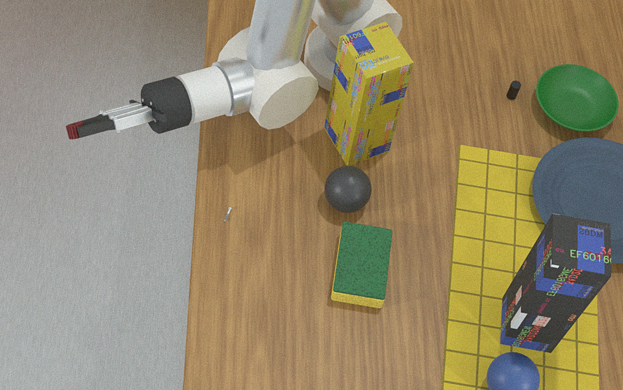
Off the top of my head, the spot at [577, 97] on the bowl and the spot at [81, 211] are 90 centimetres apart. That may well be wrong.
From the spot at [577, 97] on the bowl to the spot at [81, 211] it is 119.8 centimetres.
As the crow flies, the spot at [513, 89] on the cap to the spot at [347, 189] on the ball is 34.9 centimetres.
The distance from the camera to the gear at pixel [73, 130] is 120.6 centimetres.
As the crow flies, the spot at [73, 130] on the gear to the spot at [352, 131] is 38 centimetres.
